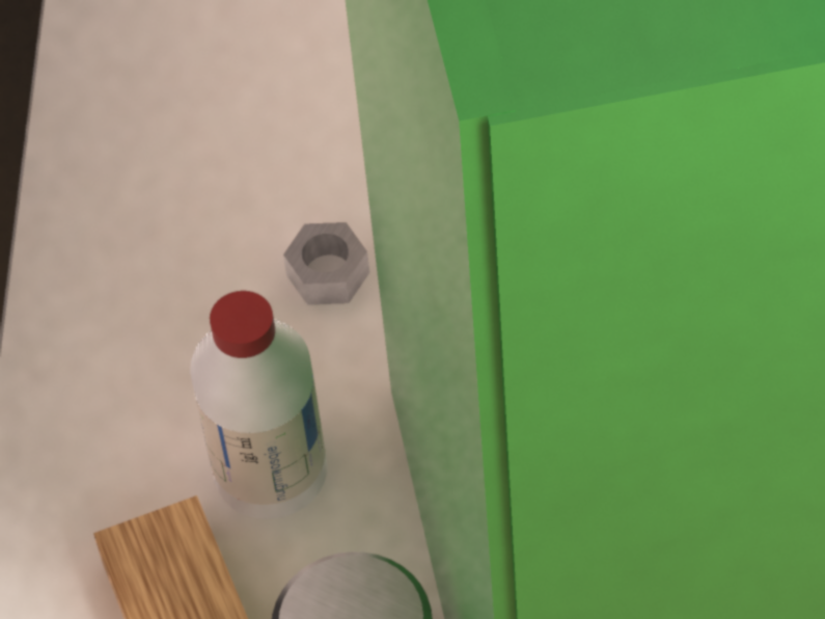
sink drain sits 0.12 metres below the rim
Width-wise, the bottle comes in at 0.06 metres.
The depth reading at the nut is 1.6 metres.
